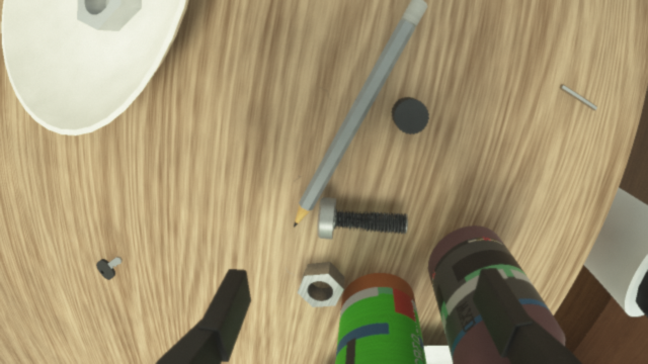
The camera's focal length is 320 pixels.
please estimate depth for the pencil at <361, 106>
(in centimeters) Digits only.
15.8

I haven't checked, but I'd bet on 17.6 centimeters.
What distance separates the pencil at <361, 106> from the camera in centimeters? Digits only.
15.8

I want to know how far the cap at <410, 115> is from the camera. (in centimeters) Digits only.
15.1

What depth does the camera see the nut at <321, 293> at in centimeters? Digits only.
20.2

